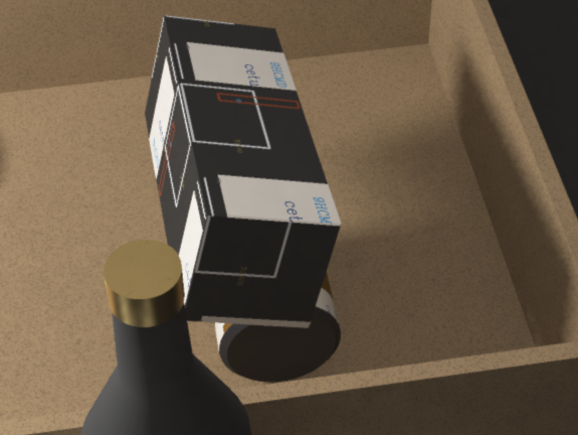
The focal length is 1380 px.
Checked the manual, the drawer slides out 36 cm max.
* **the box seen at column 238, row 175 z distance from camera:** 73.8 cm
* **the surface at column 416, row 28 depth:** 105.8 cm
